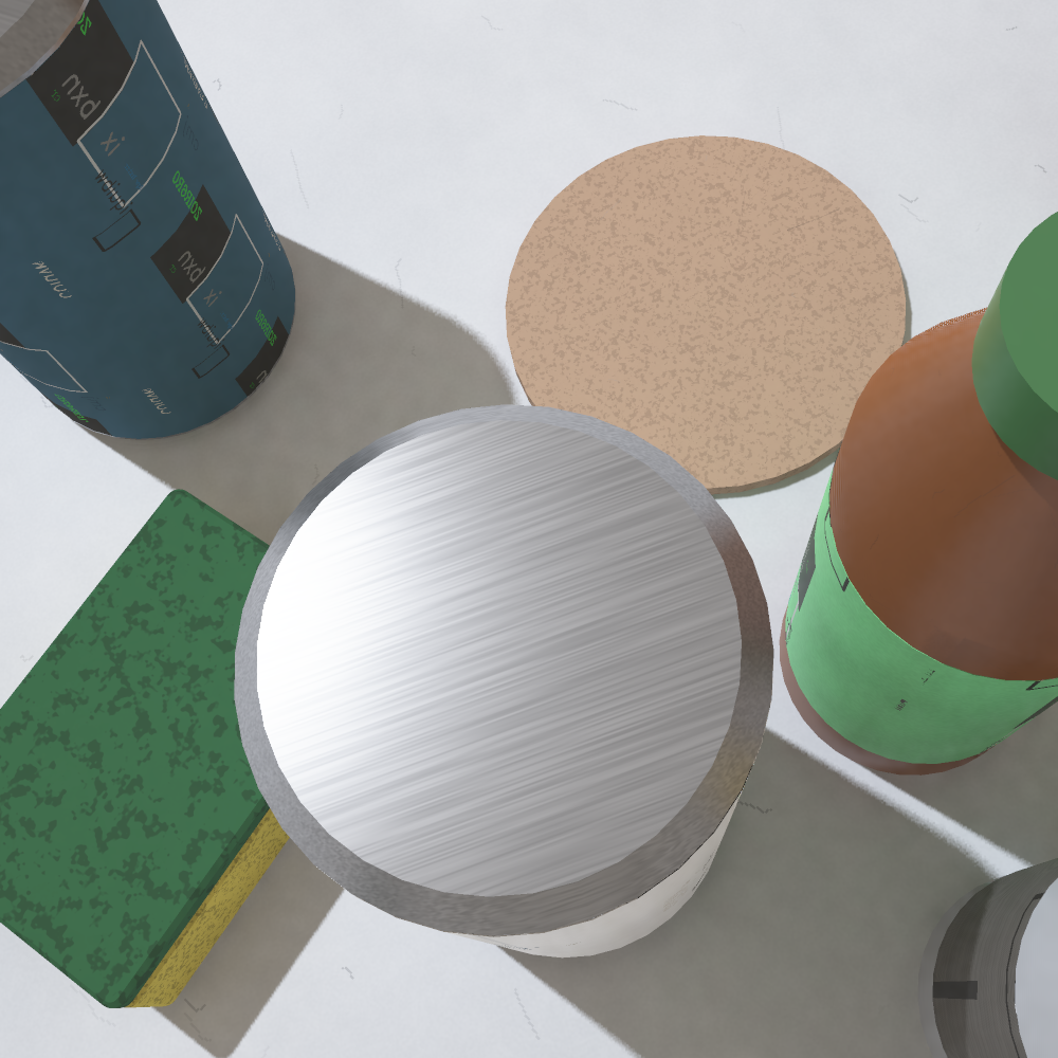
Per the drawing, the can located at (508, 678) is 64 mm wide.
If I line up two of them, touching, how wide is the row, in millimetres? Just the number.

128

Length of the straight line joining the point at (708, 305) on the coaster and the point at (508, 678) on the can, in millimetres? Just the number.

164

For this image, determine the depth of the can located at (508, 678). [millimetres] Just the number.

151

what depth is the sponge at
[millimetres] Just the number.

245

